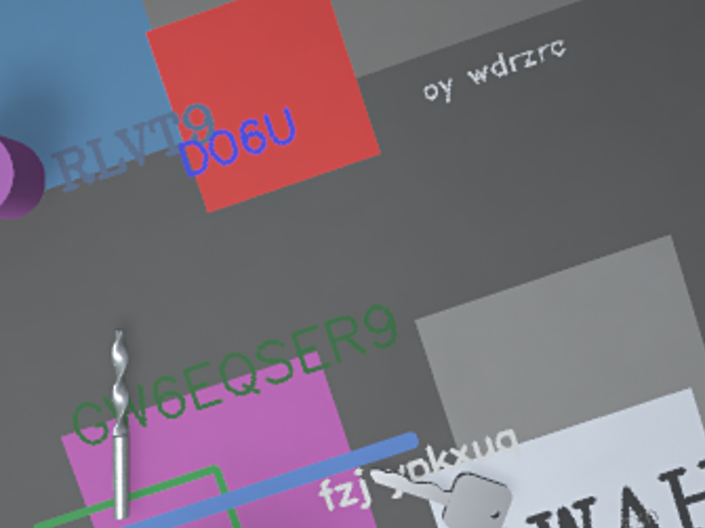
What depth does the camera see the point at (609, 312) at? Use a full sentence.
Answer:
The range from the camera to the point at (609, 312) is 289 mm.
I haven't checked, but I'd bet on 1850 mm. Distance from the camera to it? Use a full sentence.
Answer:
The point at (609, 312) is at a depth of 289 mm.
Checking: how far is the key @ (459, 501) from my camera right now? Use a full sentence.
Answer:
Seen from the camera, the key @ (459, 501) lies at a depth of 284 mm.
